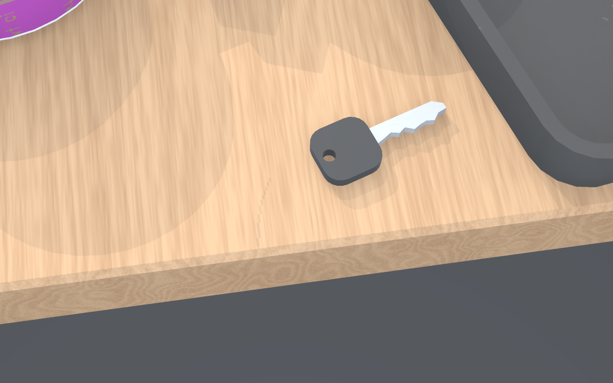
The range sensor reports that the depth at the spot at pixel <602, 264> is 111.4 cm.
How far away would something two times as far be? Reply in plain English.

That would be 222.8 cm.

